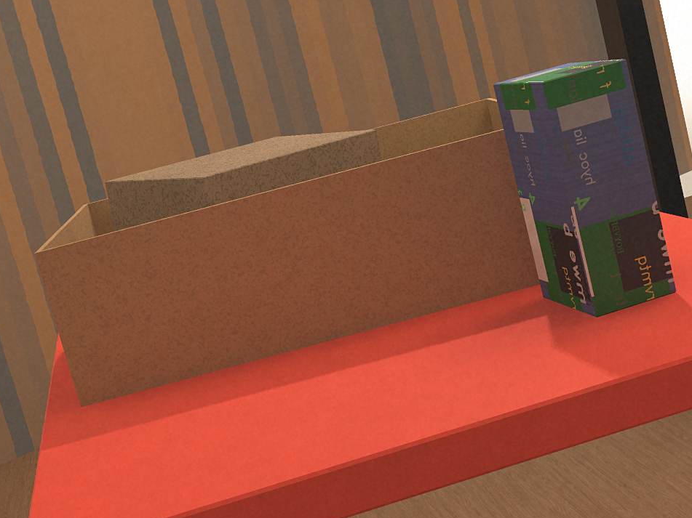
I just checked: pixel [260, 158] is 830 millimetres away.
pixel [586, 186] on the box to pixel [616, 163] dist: 20 millimetres
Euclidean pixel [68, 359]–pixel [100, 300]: 39 millimetres
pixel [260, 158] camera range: 830 millimetres
